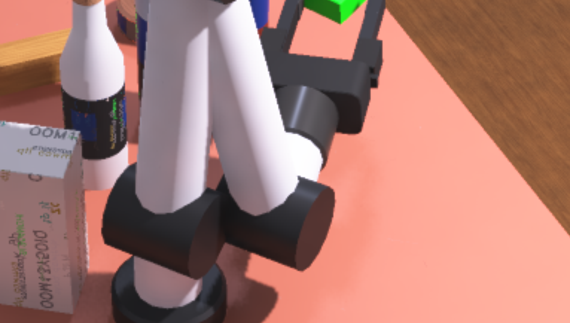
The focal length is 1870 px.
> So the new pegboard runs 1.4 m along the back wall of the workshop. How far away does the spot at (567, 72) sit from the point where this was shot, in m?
3.09
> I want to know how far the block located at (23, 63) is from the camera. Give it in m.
1.9
